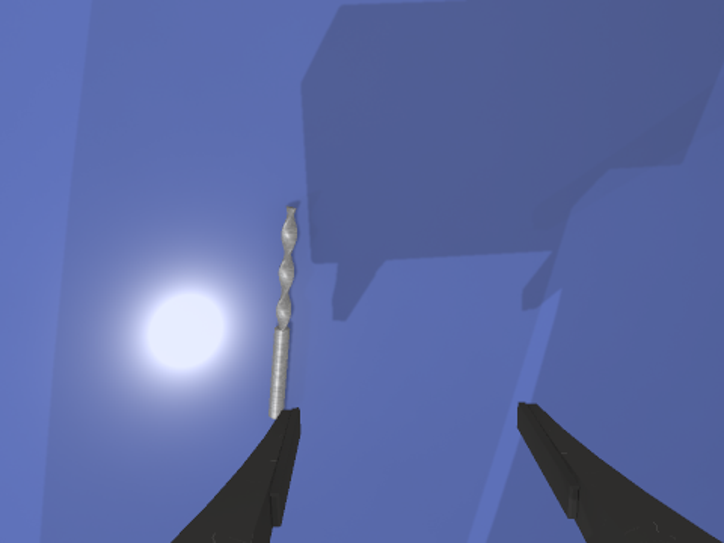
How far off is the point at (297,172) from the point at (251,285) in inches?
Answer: 1.5 inches
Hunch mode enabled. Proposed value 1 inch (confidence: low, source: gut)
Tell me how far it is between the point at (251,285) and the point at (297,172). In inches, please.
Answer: 1.5 inches
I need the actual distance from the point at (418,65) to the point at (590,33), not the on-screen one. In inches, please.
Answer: 1.9 inches
